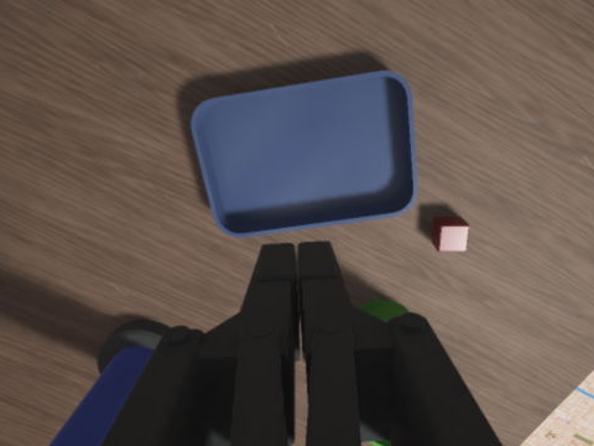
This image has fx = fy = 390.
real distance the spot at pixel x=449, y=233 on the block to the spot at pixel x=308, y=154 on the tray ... 13 centimetres
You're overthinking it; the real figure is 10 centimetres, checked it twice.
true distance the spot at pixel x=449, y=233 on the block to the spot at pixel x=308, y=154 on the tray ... 10 centimetres
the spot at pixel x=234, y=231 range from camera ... 25 centimetres
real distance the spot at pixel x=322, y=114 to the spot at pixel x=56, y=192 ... 18 centimetres
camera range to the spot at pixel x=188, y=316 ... 29 centimetres
